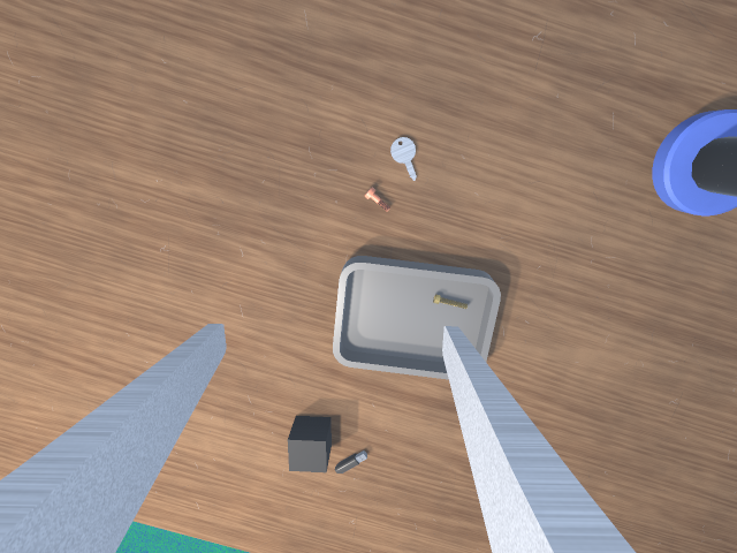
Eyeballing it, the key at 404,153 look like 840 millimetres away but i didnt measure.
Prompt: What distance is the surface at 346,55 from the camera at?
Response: 368 millimetres.

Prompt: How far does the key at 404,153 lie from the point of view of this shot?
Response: 388 millimetres.

